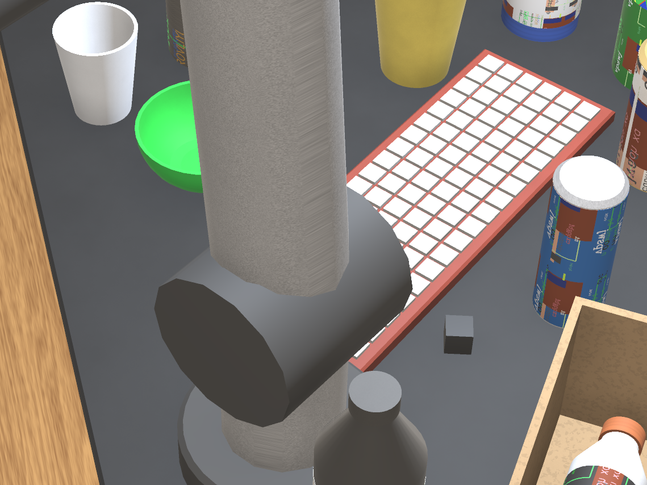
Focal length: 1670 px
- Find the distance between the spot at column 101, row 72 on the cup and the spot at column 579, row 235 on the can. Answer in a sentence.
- As the crow flies, the spot at column 101, row 72 on the cup to the spot at column 579, row 235 on the can is 0.413 m.
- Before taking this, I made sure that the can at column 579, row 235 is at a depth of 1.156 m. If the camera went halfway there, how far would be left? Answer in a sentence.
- That comes to 0.578 m.
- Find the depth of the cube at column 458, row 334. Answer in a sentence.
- The cube at column 458, row 334 has a depth from the camera of 1.2 m.
